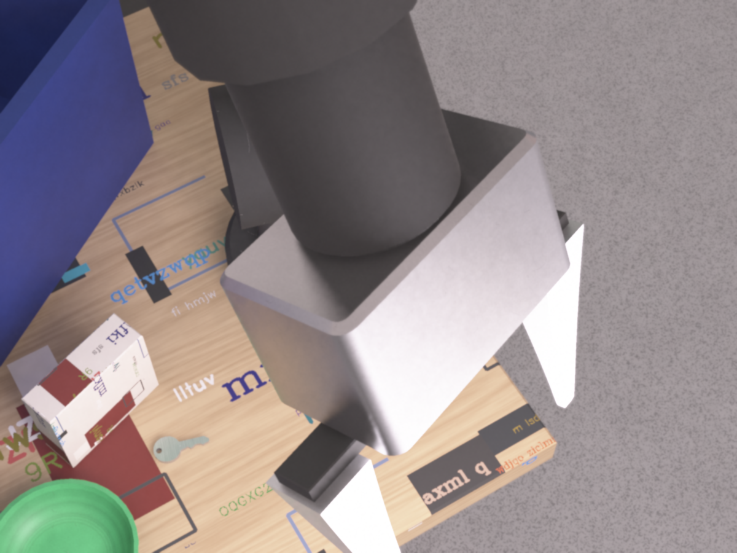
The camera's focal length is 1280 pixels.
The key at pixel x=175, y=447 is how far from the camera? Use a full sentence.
The key at pixel x=175, y=447 has a depth from the camera of 874 mm.

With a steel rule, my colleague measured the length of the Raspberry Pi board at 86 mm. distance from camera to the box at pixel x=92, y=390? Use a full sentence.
Seen from the camera, the box at pixel x=92, y=390 lies at a depth of 827 mm.

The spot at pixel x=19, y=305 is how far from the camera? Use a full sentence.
The distance between the lens and the spot at pixel x=19, y=305 is 903 mm.

